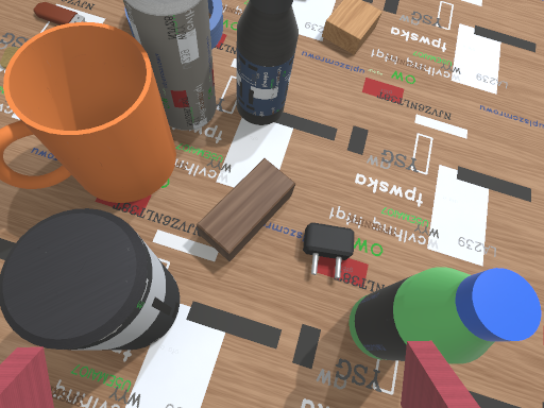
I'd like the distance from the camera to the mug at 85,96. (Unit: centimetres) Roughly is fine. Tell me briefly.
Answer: I'd estimate 30 cm.
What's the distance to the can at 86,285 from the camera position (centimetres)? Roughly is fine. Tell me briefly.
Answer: 17 cm from the camera.
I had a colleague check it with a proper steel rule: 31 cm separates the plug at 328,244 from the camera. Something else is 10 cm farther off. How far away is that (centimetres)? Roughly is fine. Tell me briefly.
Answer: It works out to 41 cm.
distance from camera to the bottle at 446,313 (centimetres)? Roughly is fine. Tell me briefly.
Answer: The camera is 18 cm from the bottle at 446,313.
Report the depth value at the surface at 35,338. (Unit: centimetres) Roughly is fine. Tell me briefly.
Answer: Depth: 17 cm.
